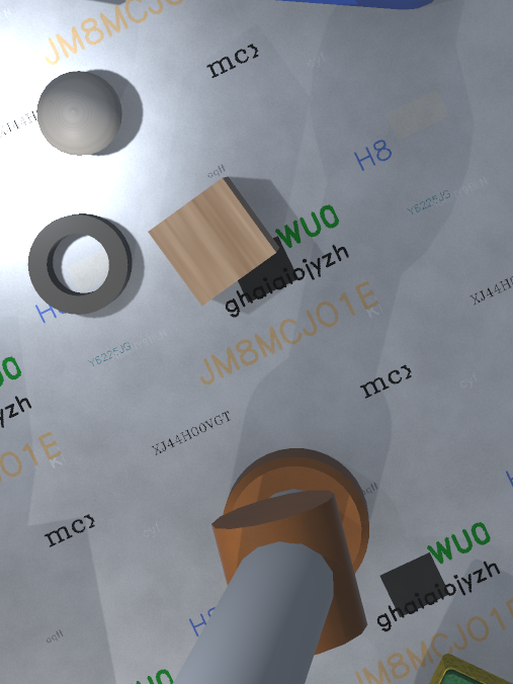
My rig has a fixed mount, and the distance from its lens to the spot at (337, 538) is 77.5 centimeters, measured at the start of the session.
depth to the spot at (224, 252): 85.4 centimeters
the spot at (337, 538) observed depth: 77.5 centimeters
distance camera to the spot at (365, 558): 91.3 centimeters
